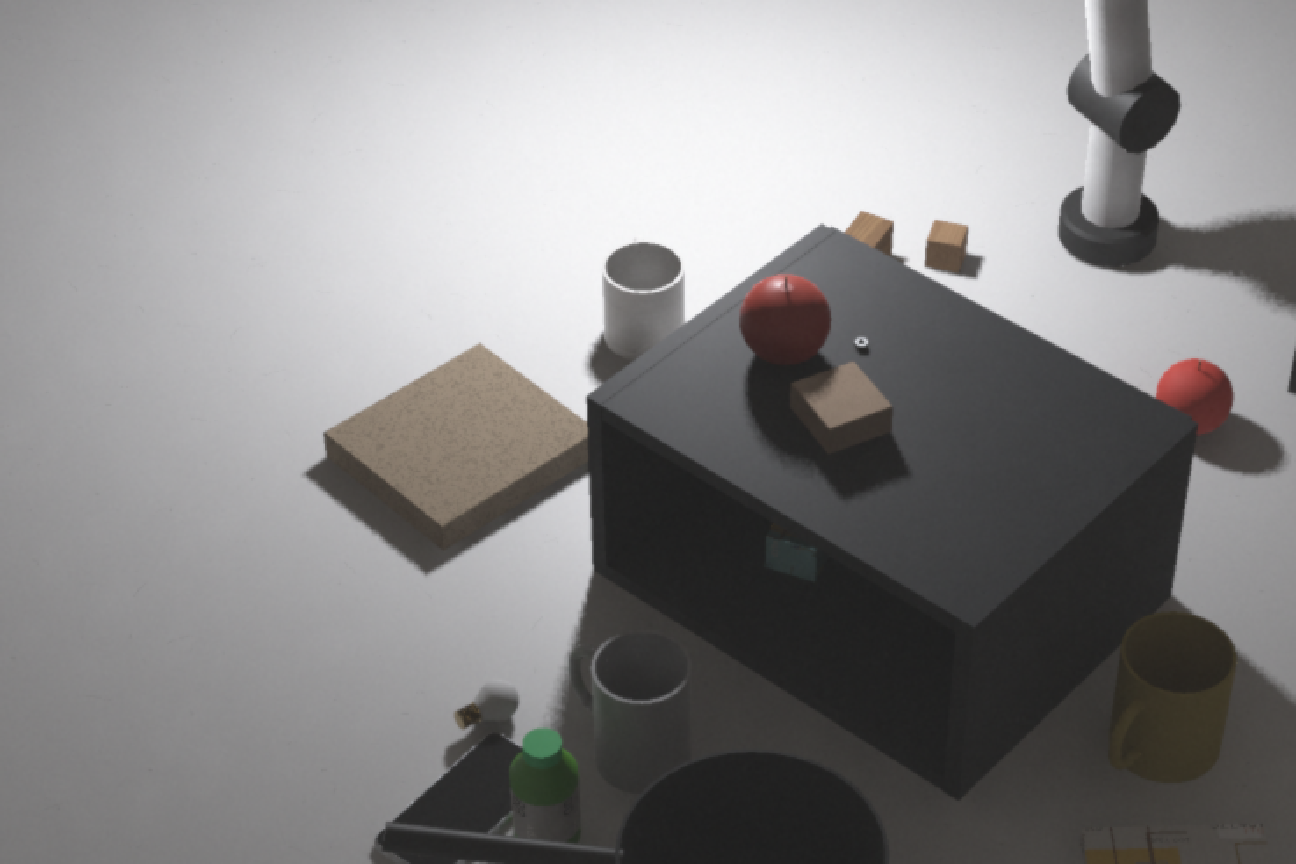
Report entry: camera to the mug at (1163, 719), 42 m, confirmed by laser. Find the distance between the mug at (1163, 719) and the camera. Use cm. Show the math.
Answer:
42 m can't be right, so I'll go by the picture.
Actual span ≈ 13.6 cm
Endpoints: (1160, 782), (1184, 614)
Span in pixels = √((1184 - 1160)² + (782 - 614)²) = 170 px
Focal length ≈ 2850 px
Distance = focal length × actual span / span in pixels = 2850 × 13.6 / 170 = 228.0 cm
